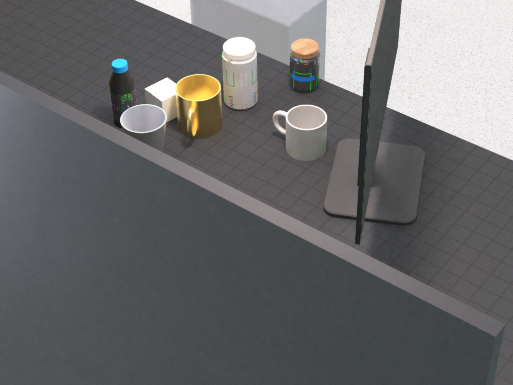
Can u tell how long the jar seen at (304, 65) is 0.11 m, roughly.
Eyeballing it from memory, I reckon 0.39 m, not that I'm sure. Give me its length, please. Roughly 0.11 m at its longest.
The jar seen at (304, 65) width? About 0.06 m.
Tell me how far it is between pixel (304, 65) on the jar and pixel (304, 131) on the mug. My estimate is 0.21 m.
